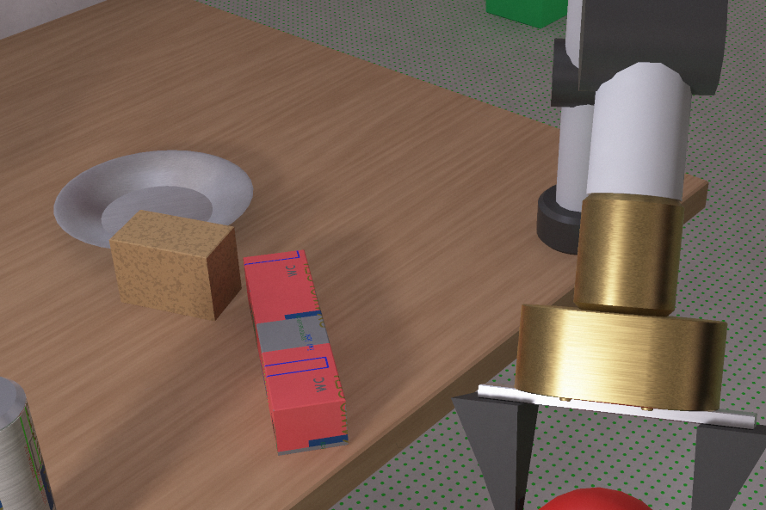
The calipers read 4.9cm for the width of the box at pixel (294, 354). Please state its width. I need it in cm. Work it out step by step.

Physical size ≈ 4.9 cm (given)
No estimate is needed, so the answer is 4.9 cm.
